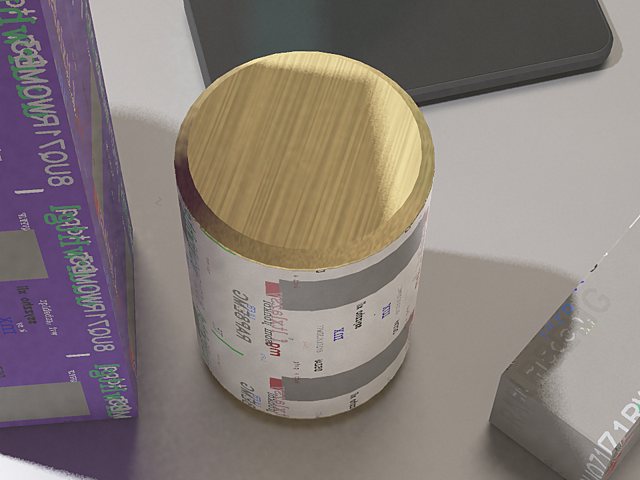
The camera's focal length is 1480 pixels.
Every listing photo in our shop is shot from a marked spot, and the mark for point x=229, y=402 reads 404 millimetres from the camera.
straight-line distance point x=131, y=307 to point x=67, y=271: 74 millimetres
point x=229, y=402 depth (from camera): 404 millimetres
